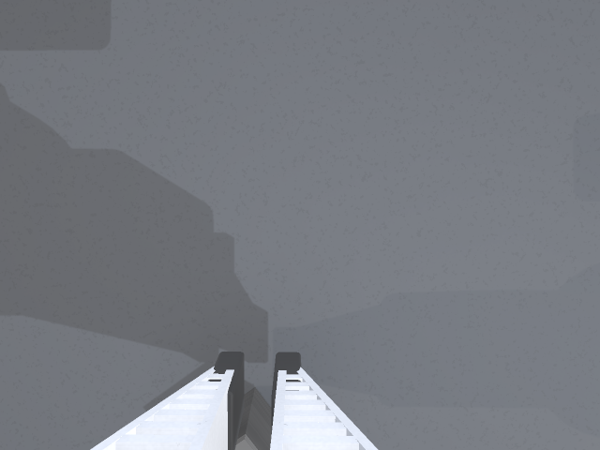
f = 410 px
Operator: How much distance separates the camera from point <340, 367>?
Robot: 6 inches
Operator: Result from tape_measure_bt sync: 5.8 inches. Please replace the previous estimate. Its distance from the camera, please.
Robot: 5.8 inches
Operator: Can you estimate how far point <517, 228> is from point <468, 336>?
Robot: 1.7 inches
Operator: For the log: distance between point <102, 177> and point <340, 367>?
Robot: 4.2 inches
